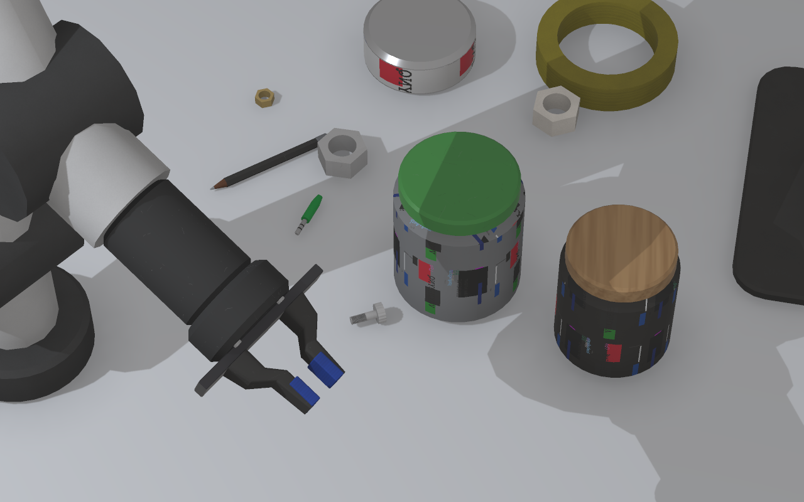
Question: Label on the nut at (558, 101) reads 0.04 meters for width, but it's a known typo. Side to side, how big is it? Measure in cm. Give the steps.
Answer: Distance from the camera ≈ 162.7 cm
Opposite edges: (533, 109), (577, 113)
Span in the image = sqrt((577 - 533)^2 + (113 - 109)^2) = 44 px
Focal length ≈ 2210 px
Actual span = distance from the camera * span in the image / focal length = 162.7 * 44 / 2210 = 3.2 cm
